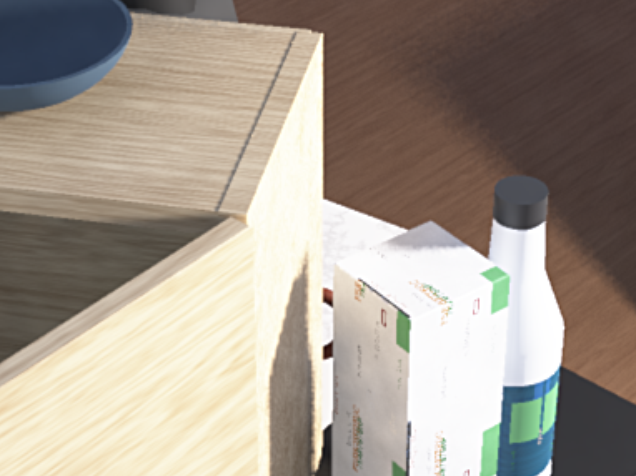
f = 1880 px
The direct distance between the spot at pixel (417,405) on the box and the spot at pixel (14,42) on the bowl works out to 0.3 m.
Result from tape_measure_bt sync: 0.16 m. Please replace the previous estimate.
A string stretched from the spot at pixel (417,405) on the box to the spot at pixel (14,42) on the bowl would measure 0.16 m.
